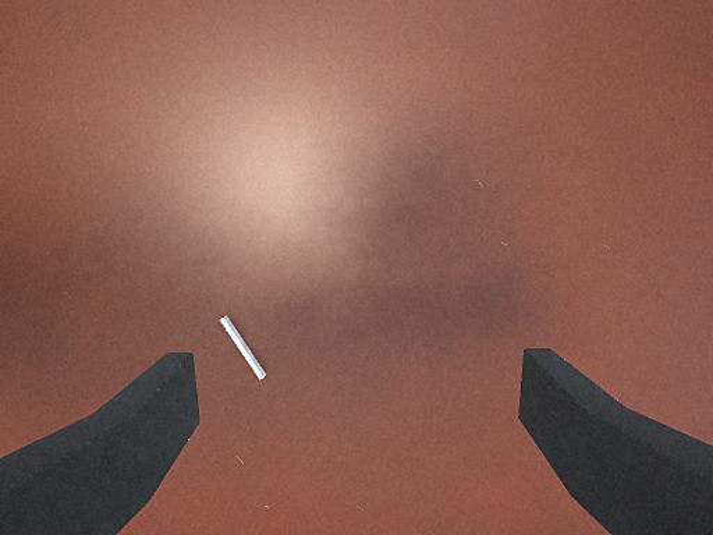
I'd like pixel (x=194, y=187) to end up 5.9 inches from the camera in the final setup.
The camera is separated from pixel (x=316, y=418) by 9.1 inches.
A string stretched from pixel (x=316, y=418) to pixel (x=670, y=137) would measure 9.3 inches.
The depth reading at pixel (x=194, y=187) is 8.2 inches.
